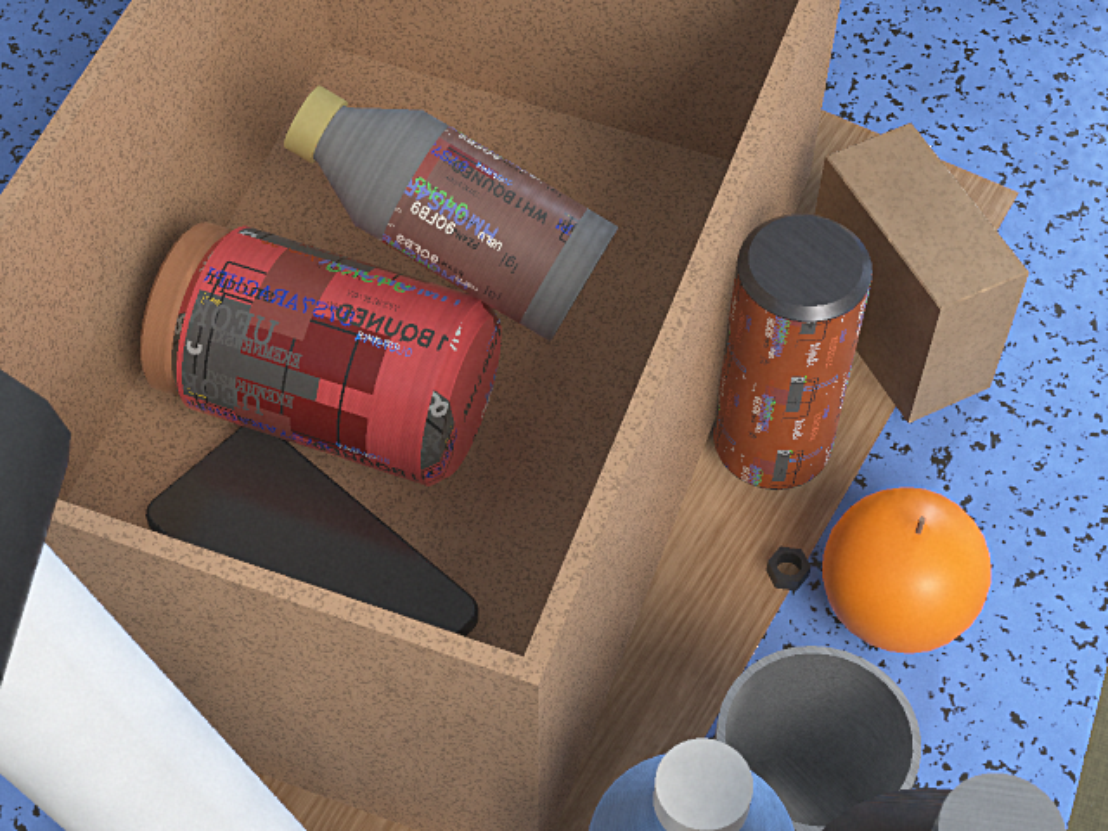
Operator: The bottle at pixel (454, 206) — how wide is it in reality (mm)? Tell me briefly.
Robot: About 54 millimetres across.
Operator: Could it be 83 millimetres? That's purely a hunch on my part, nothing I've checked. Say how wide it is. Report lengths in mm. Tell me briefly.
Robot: 54 millimetres or so.
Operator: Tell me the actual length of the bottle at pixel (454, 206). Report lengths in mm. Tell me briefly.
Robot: 137 millimetres end to end.
